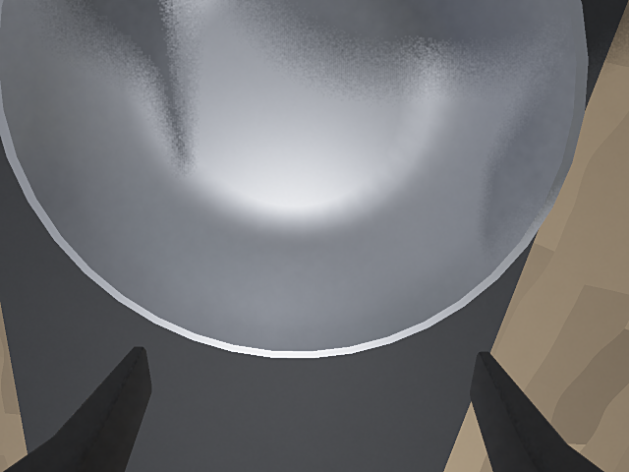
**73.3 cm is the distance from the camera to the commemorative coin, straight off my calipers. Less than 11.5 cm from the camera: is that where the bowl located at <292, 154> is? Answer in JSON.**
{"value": false}

